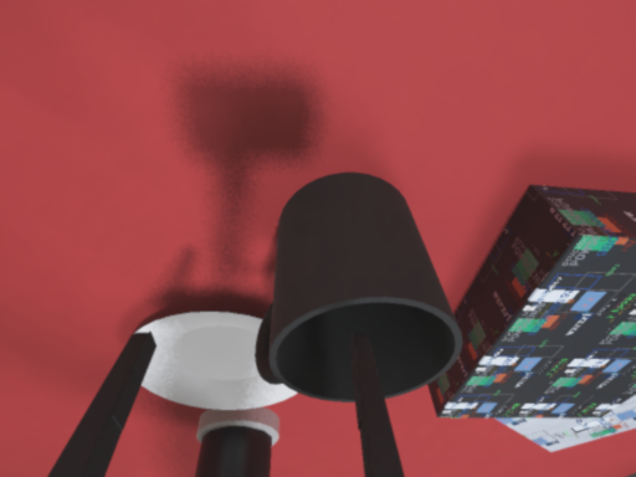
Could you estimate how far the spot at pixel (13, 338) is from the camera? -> 279mm.
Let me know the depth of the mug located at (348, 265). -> 139mm.
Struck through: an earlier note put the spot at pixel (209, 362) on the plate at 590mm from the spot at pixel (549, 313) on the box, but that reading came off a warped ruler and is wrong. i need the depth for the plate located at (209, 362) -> 307mm.
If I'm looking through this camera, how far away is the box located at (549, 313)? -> 208mm.
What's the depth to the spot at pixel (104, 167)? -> 185mm.
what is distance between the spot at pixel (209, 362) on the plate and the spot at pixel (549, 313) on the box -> 263mm.
